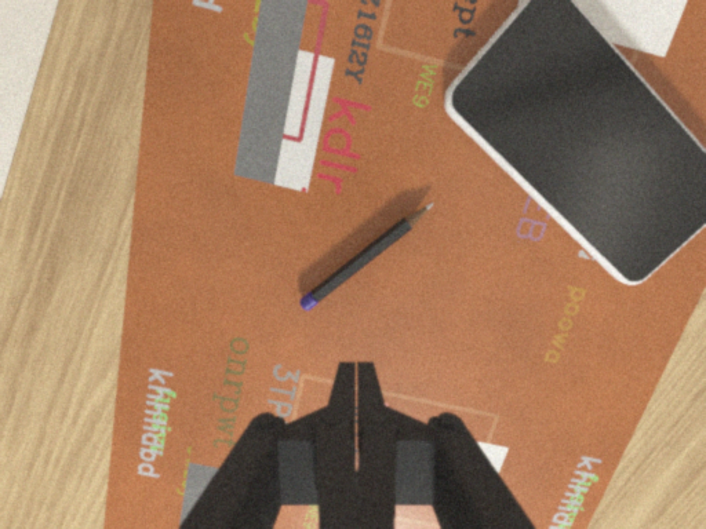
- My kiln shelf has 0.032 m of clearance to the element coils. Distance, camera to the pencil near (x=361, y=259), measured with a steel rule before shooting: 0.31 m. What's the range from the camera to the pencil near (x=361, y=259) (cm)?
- 31 cm.
